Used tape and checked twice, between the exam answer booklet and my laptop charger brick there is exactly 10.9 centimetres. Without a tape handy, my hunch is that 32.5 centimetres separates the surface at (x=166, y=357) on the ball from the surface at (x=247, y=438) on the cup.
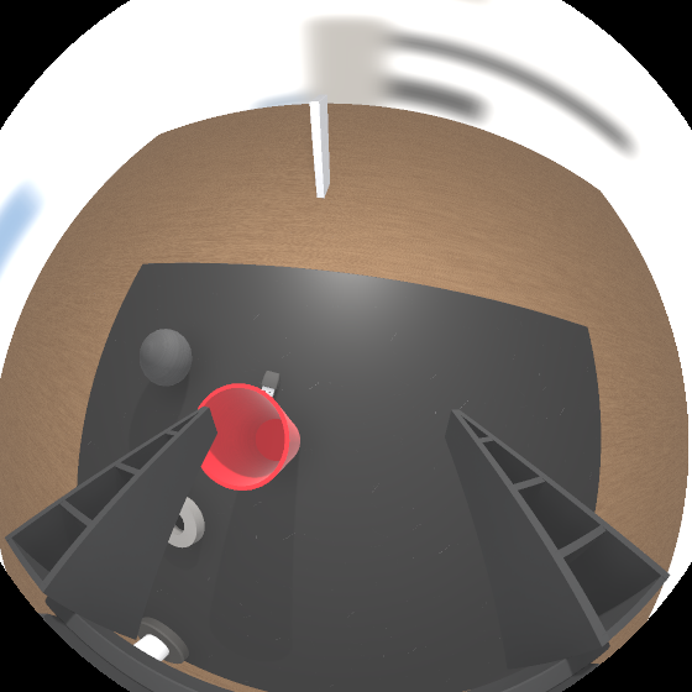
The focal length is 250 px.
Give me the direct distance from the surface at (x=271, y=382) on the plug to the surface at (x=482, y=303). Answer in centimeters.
29.1 centimetres.
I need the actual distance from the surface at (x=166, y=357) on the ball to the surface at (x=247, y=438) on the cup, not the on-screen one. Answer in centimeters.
12.1 centimetres.
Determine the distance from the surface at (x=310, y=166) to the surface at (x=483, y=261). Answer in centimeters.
161.5 centimetres.
